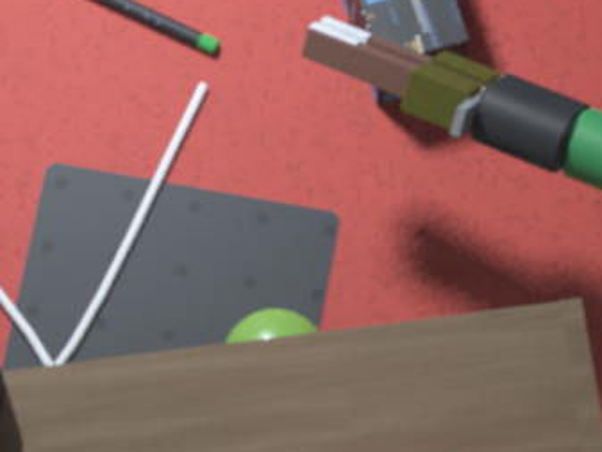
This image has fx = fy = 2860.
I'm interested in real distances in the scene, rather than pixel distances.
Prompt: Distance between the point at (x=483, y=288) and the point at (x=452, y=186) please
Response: 7 centimeters

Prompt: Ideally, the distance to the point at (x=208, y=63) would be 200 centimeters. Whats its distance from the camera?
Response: 195 centimeters

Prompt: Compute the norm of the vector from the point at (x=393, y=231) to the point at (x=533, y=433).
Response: 44 centimeters

